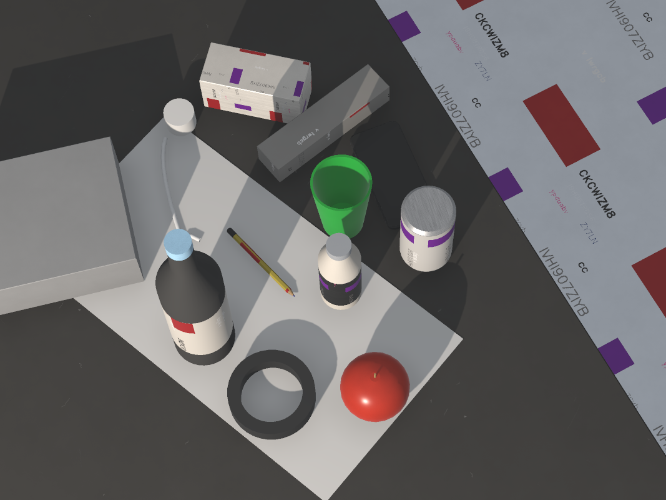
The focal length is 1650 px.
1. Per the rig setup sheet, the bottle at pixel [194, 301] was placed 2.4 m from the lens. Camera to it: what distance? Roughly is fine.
2.4 m.
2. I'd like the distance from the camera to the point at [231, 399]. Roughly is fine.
2.6 m.
